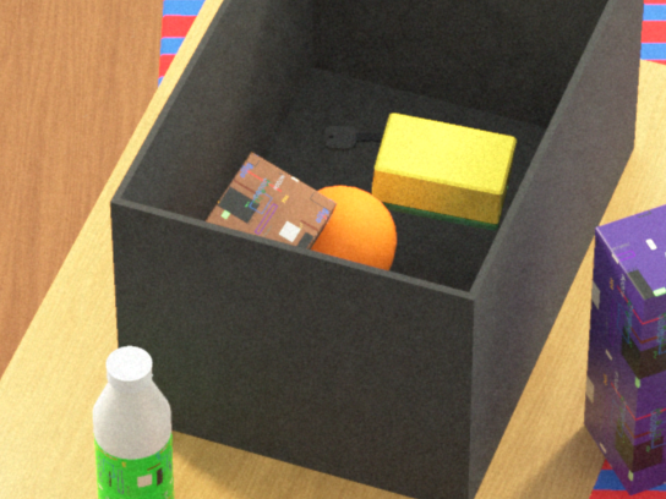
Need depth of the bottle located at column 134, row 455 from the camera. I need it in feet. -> 9.9 feet
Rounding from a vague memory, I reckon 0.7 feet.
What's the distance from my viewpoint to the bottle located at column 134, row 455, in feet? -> 9.9 feet
